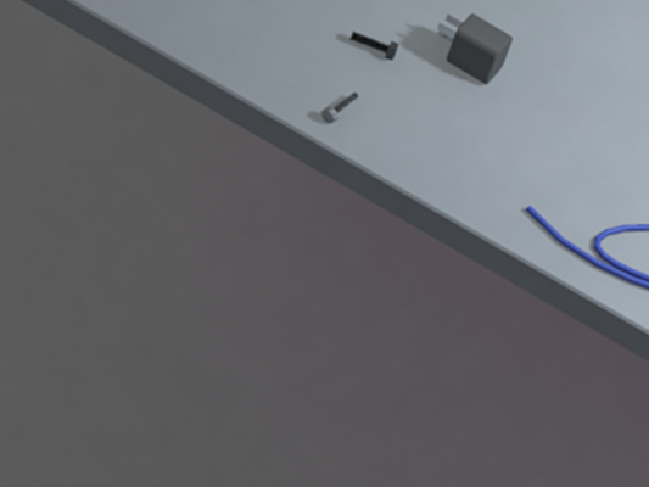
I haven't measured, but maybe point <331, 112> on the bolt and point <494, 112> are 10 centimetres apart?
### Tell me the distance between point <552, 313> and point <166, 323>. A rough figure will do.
Roughly 45 centimetres.

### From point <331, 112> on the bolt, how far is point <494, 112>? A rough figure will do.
The distance is about 13 centimetres.

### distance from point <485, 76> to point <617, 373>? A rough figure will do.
Somewhere around 107 centimetres.

